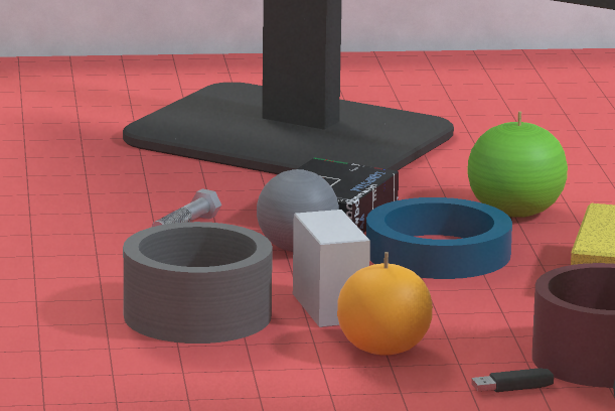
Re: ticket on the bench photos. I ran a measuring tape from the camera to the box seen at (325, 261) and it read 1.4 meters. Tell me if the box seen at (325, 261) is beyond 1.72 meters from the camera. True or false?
false

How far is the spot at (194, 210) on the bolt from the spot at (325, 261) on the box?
0.16 meters

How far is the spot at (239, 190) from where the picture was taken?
1.61 meters

